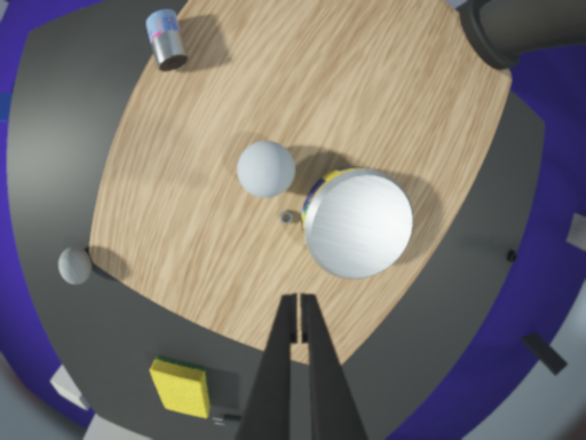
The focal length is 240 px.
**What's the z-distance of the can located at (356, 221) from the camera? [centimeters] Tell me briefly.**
16 centimeters or so.

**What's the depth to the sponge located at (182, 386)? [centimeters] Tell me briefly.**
Depth: 21.7 centimeters.

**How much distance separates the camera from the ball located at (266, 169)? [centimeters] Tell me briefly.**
14.1 centimeters from the camera.

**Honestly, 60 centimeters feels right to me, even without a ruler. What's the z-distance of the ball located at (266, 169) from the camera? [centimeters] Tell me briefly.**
Its depth is about 14.1 centimeters.

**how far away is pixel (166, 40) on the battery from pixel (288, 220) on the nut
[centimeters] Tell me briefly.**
Around 17.3 centimeters, point to point.

